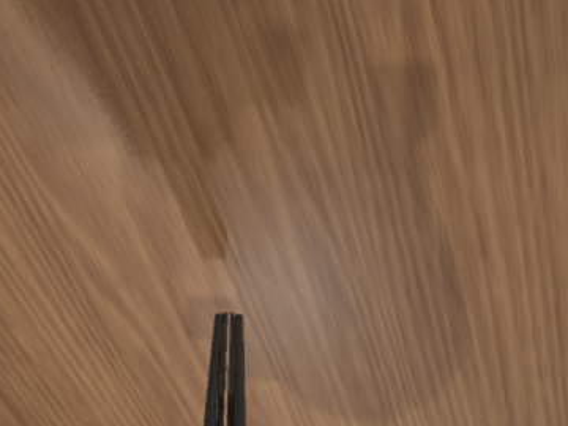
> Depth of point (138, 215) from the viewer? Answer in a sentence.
The depth of point (138, 215) is 16.4 centimetres.
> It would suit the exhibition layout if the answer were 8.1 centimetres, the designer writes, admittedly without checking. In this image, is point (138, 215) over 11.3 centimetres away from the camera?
yes
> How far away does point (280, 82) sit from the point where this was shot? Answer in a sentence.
The z-distance from the camera to point (280, 82) is 15.8 centimetres.
